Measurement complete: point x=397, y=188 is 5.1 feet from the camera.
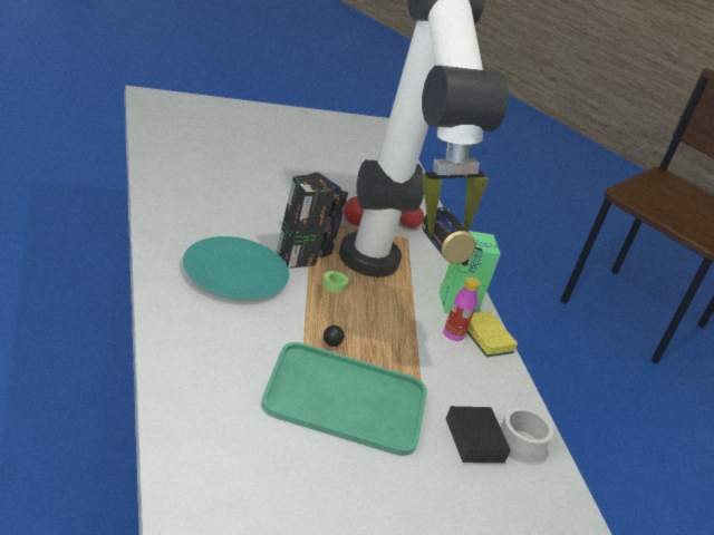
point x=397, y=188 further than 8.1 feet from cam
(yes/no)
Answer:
No.
